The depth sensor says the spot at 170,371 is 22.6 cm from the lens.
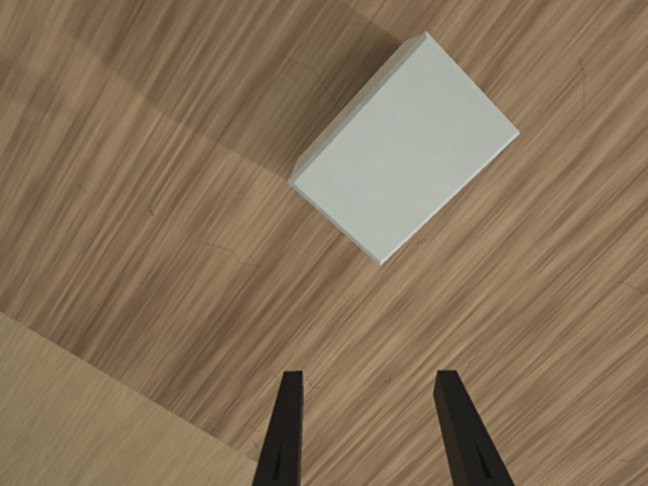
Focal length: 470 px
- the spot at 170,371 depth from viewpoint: 22.6 cm
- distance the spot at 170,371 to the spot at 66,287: 6.1 cm
